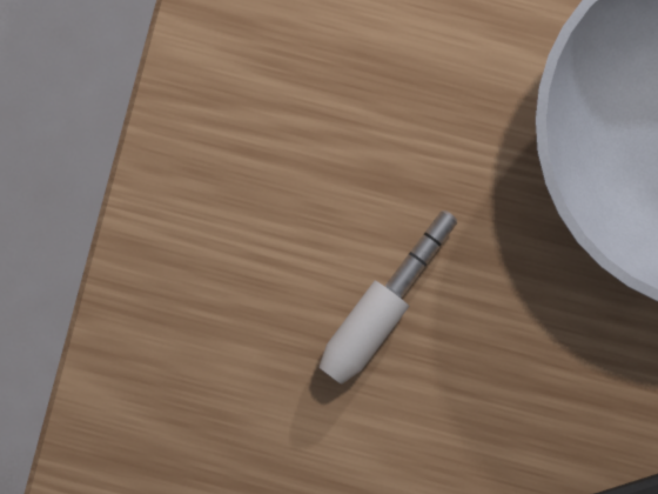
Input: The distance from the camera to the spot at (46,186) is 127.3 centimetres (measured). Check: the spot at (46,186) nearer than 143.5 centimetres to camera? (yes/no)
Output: yes
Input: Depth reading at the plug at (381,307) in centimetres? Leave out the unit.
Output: 47.5
